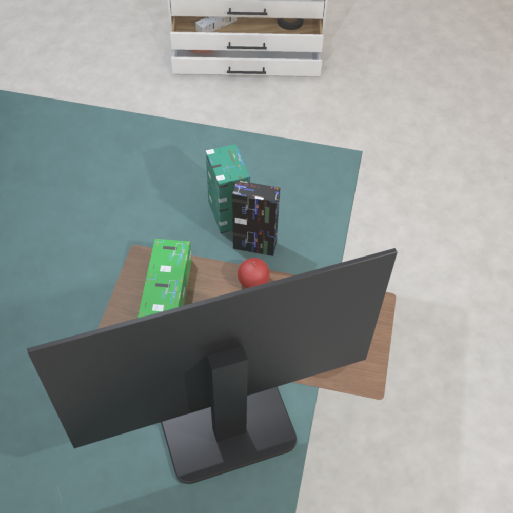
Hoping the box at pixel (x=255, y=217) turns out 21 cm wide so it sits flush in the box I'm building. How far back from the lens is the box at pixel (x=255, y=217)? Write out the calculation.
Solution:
Real span ≈ 9.1 cm
Opposite edges: (232, 216), (277, 219)
Apparent span = sqrt((277 - 232)^2 + (219 - 216)^2) = 45 px
Focal length ≈ 730 px
Distance = focal length * real span / apparent span = 730 * 9.1 / 45 = 147.6 cm
